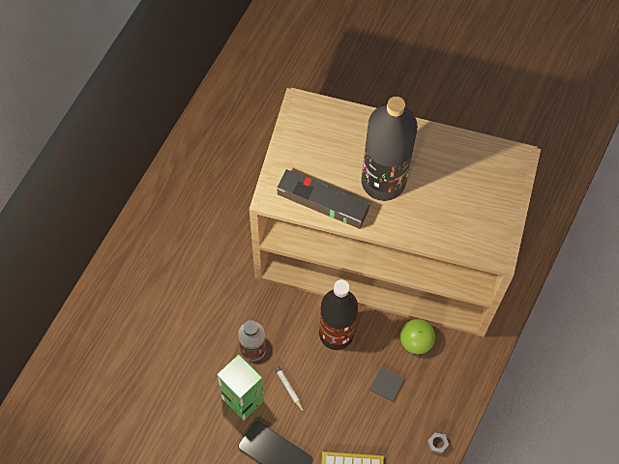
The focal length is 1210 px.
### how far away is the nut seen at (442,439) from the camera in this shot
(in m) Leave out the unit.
2.55

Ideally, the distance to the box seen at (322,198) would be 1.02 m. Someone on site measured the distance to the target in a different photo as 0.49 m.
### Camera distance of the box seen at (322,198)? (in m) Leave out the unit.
2.31

